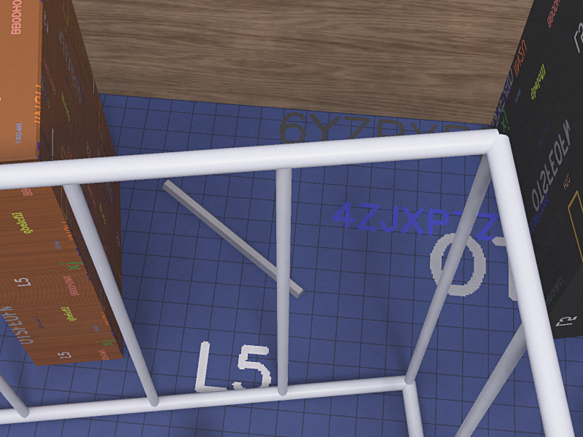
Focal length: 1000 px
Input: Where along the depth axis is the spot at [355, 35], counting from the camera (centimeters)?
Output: 127.6
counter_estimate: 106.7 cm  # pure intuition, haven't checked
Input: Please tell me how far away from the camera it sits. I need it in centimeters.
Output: 127.6
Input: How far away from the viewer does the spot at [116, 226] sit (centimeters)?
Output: 43.7
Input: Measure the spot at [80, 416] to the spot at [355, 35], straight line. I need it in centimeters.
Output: 93.5
